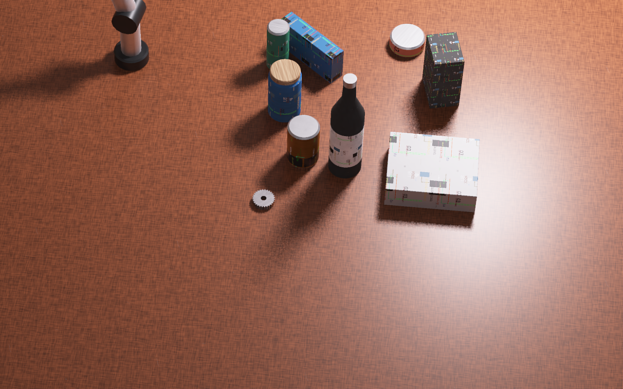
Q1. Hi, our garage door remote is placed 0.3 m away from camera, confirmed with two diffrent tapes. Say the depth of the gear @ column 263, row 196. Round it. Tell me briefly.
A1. Roughly 4.5 m.

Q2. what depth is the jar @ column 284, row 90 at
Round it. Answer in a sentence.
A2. The camera is 4.6 m from the jar @ column 284, row 90.

